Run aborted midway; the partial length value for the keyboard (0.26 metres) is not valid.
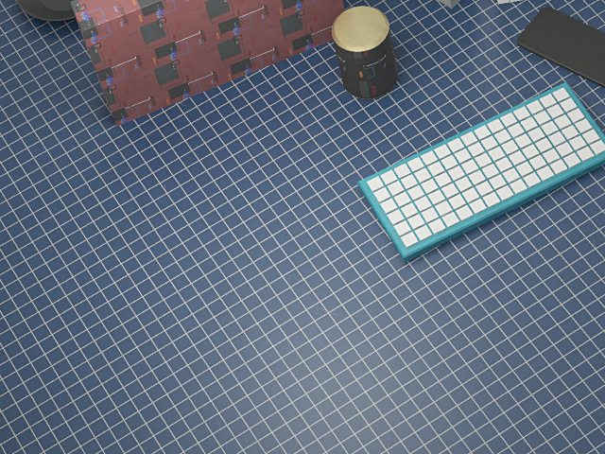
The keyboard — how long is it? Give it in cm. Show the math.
Distance from the camera ≈ 261.1 cm
Edge pixels: (380, 222), (592, 118)
Span in the image = √((592 − 380)² + (222 − 118)²) = 236 px
Focal length ≈ 2090 px
Physical span = distance from the camera × span in the image / focal length = 261.1 × 236 / 2090 = 29.5 cm
